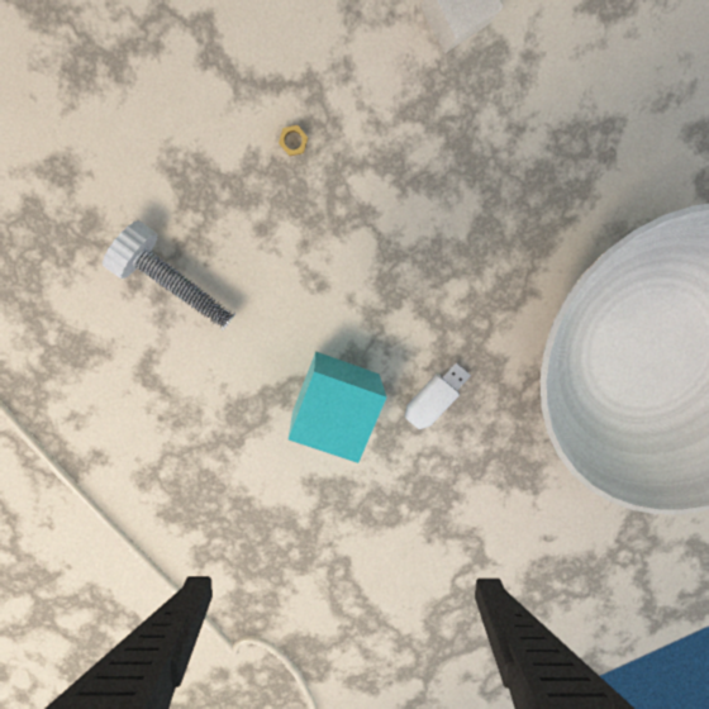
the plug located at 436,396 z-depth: 0.3 m
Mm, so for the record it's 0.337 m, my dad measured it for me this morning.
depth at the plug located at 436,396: 0.337 m
